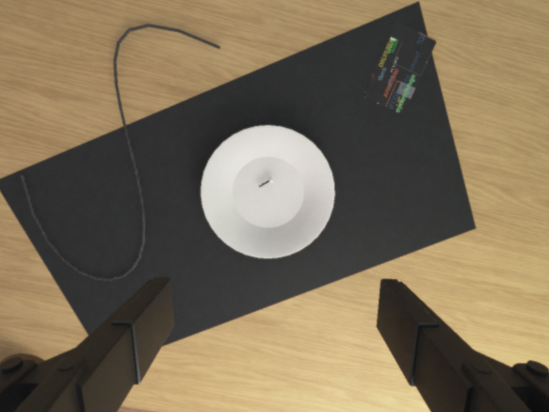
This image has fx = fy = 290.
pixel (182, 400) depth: 41.1 cm.
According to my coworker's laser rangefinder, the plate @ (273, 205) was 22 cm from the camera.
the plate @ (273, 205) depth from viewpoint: 22 cm.
